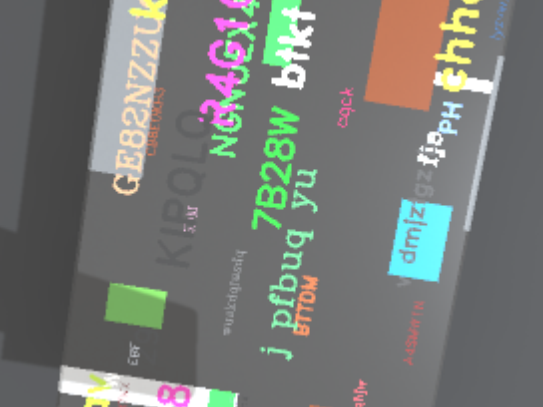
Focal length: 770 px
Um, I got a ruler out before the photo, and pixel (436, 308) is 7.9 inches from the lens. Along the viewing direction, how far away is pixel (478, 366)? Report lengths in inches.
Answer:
about 9.2 inches
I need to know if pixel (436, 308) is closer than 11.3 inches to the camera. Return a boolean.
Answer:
true
